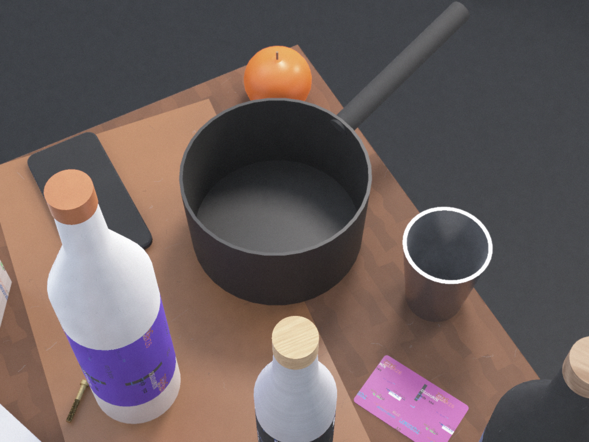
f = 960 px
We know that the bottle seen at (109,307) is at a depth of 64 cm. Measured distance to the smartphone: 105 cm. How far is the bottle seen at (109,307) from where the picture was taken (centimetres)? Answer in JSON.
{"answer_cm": 64}
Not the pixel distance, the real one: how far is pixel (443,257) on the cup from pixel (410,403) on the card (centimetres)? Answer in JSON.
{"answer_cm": 13}
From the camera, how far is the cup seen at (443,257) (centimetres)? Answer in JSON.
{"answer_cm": 86}
